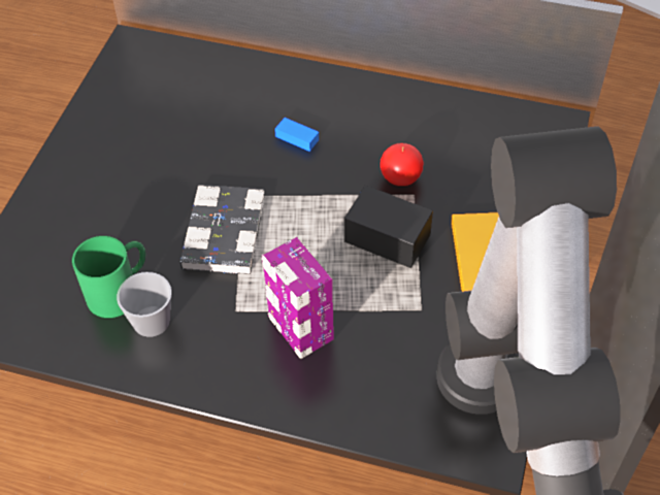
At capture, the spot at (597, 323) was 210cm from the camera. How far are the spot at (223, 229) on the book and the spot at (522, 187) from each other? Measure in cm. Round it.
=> I get 84cm.
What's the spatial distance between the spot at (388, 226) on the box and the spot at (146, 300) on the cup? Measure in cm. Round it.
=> Straight line: 43cm.
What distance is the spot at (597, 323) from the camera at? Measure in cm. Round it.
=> 210cm.
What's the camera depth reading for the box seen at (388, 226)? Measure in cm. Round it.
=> The depth is 174cm.
